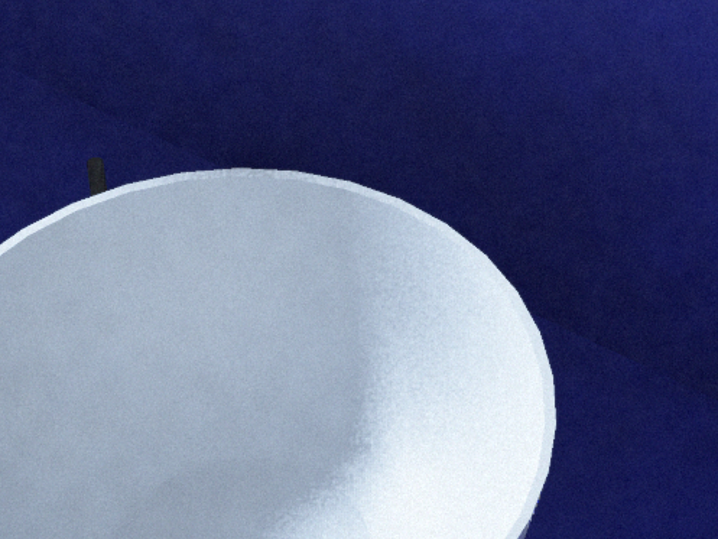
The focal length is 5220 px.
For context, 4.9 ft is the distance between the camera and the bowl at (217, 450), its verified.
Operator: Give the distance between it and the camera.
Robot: 4.9 ft
